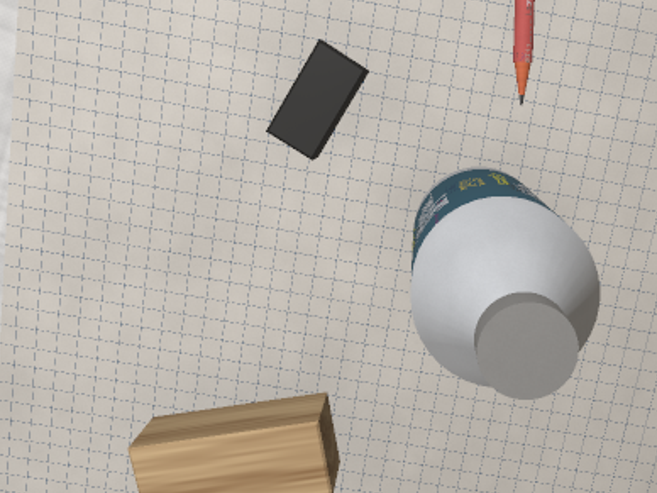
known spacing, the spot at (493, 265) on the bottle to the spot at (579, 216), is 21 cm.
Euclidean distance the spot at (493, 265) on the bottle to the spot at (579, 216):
21 cm
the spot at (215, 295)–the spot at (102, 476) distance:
14.4 cm
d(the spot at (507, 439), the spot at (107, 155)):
29.8 cm
